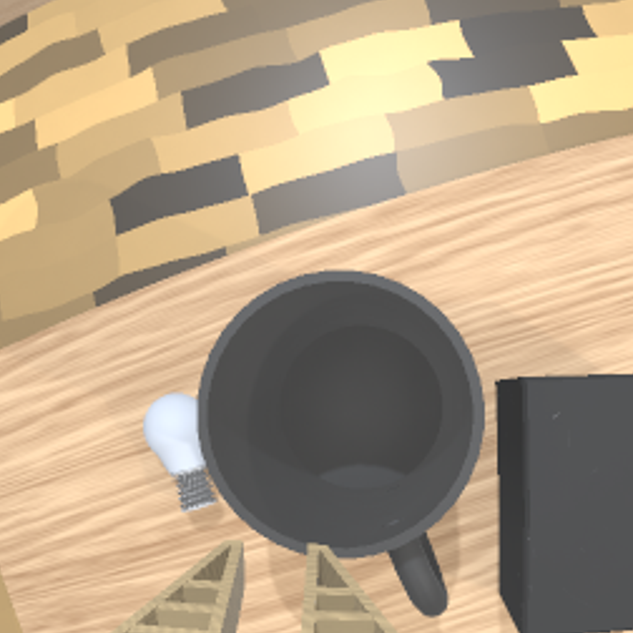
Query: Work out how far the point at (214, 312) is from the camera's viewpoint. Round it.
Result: In camera coordinates, the point at (214, 312) has a depth of 29 cm.
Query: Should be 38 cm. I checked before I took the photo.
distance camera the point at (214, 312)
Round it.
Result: The camera sees the point at (214, 312) at a depth of 38 cm.
